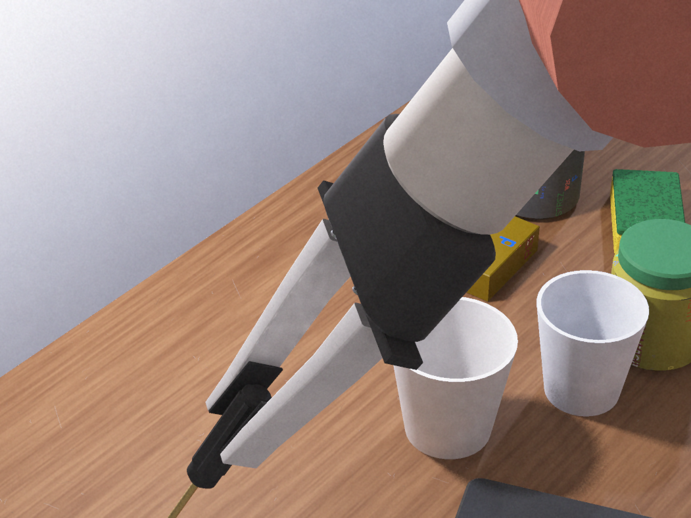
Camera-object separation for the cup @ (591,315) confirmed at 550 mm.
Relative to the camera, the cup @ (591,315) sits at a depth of 550 mm.
